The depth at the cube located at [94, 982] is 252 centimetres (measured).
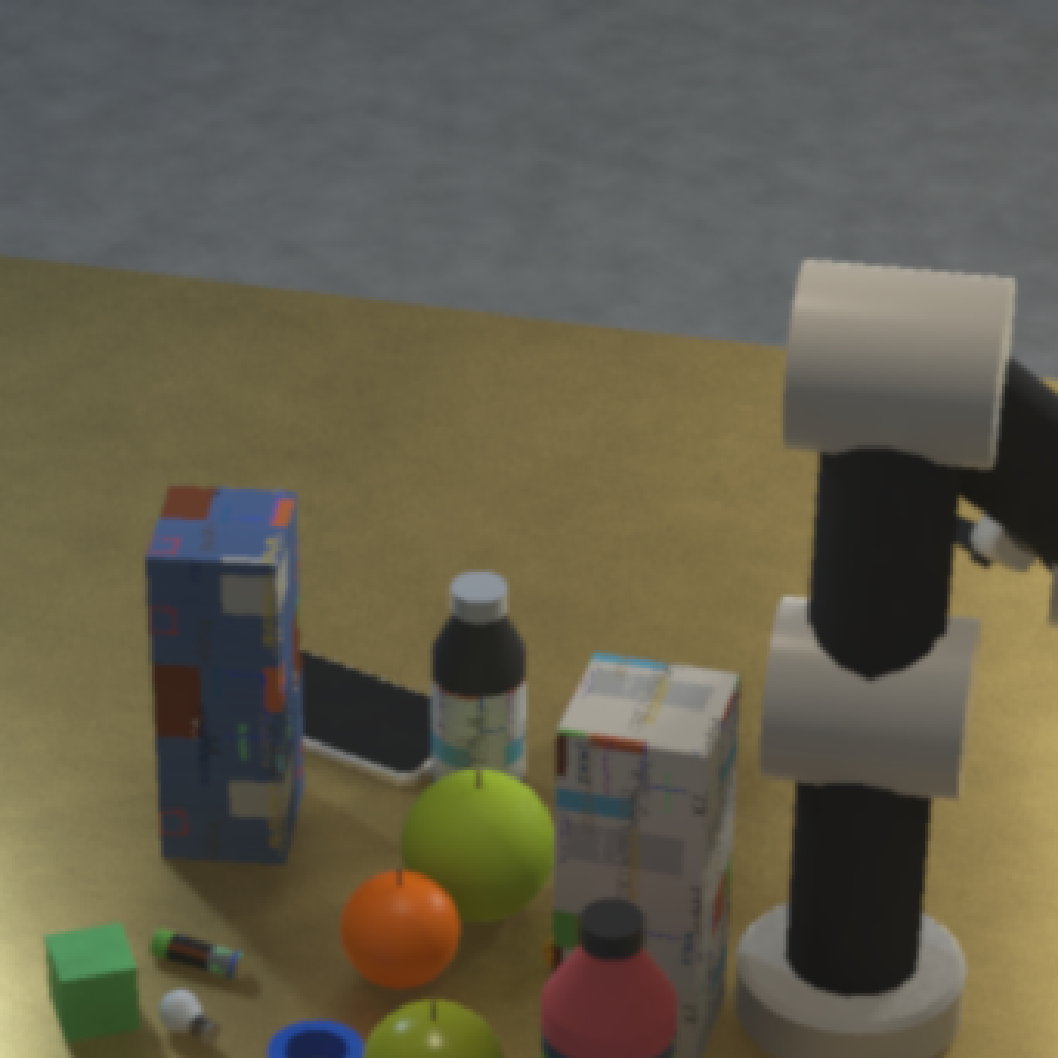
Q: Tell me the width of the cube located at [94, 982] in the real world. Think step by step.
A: Distance from the camera = 252.0 cm (as stated)
Edges: (49, 989), (135, 975)
Apparent span = sqrt((135 - 49)^2 + (989 - 975)^2) = 87 px
Focal length ≈ 3880 px
Actual span = distance from the camera * apparent span / focal length = 252.0 * 87 / 3880 = 5.7 cm
